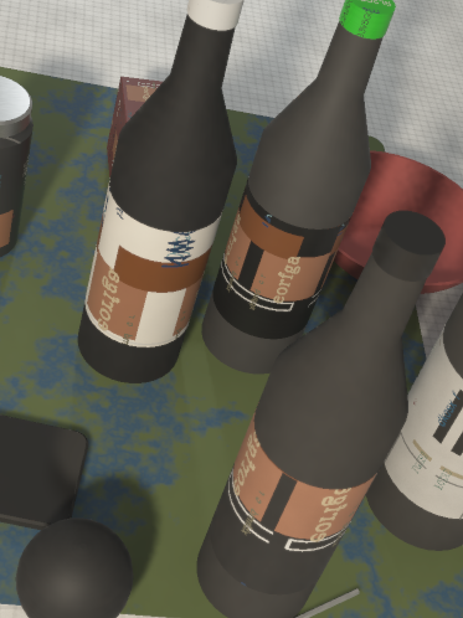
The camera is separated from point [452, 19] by 129.5 centimeters.
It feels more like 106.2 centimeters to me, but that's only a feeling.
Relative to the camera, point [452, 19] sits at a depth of 129.5 centimeters.
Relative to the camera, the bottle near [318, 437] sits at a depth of 55.1 centimeters.
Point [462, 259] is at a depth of 94.3 centimeters.
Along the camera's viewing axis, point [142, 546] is 70.3 centimeters out.
